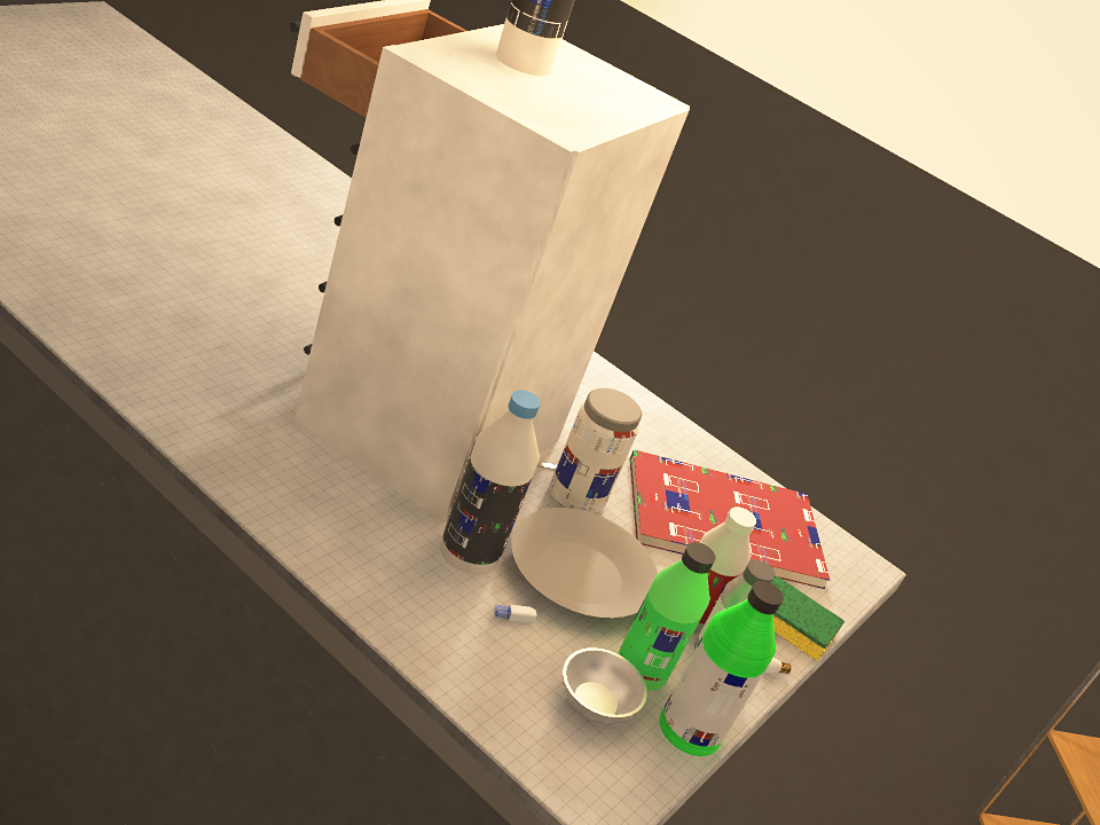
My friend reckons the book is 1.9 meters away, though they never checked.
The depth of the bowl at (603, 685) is 1.2 meters.
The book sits 1.5 meters from the camera.
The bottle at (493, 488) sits 1.2 meters from the camera.
